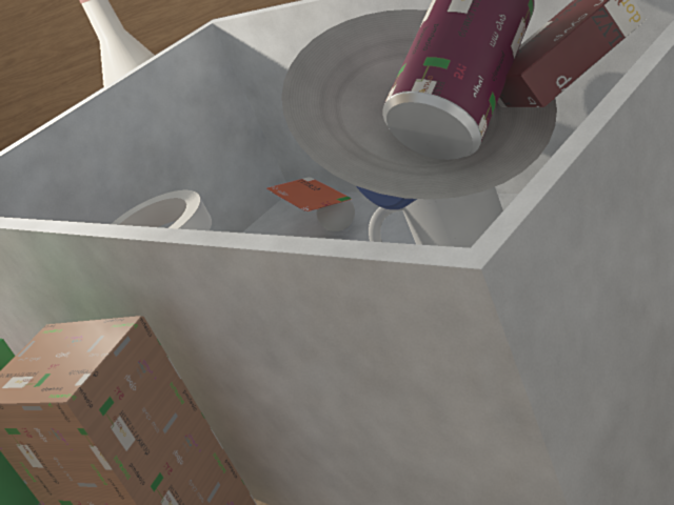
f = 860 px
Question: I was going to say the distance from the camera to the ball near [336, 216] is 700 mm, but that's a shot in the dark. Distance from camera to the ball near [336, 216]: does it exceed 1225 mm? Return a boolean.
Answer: False

